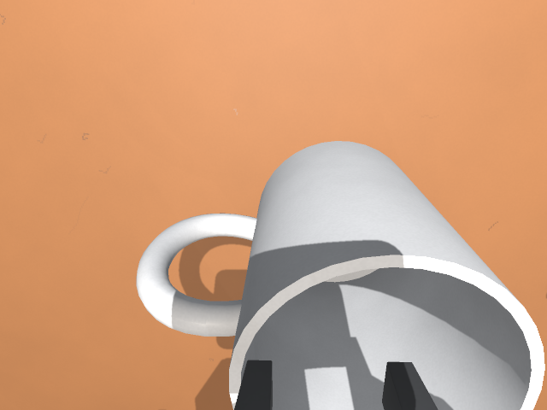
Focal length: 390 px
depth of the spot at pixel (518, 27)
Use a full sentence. The depth of the spot at pixel (518, 27) is 15.8 cm.
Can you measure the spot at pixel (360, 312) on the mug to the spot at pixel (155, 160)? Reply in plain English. Straight-line distance, the spot at pixel (360, 312) on the mug to the spot at pixel (155, 160): 11.7 cm.
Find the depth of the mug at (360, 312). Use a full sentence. The z-distance from the camera to the mug at (360, 312) is 17.7 cm.
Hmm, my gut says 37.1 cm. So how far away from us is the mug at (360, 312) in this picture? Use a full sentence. The mug at (360, 312) is at a depth of 17.7 cm.
